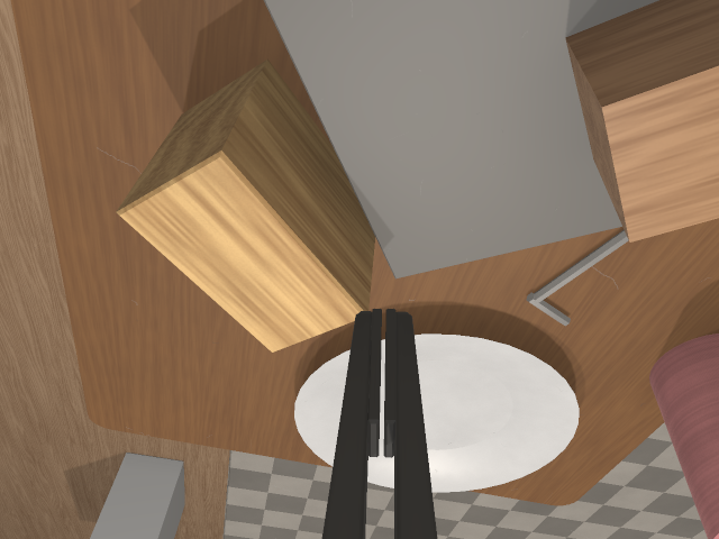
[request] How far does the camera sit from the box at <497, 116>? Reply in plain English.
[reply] Maybe 208 mm.
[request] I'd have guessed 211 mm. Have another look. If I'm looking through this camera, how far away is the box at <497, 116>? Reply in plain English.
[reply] 208 mm from the camera.
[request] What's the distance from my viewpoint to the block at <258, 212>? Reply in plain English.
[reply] About 202 mm.
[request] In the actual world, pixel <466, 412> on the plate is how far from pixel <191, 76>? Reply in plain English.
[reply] Around 290 mm, point to point.
